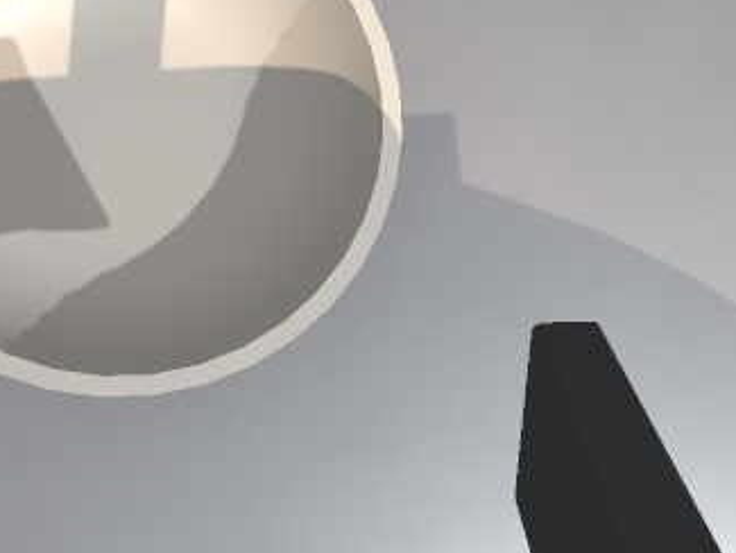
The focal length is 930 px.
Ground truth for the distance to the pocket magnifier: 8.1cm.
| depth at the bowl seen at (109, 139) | 15.8cm. |
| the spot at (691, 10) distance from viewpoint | 18.9cm. |
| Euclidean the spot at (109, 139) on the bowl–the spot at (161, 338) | 3.7cm. |
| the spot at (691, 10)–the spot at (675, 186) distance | 3.6cm. |
